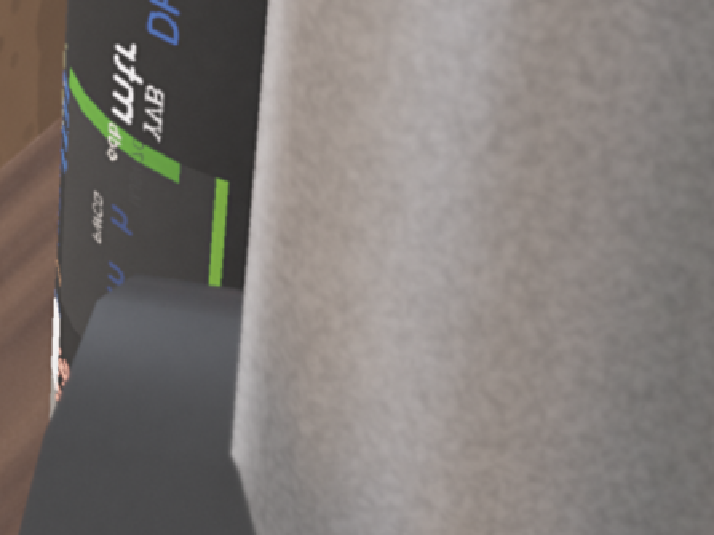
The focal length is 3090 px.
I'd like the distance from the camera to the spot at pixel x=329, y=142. 0.154 meters.
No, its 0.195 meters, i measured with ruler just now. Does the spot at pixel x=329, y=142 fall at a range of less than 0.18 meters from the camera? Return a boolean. False
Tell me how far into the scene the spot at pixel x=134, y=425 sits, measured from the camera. 0.226 meters.
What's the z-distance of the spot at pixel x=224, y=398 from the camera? 0.23 meters.
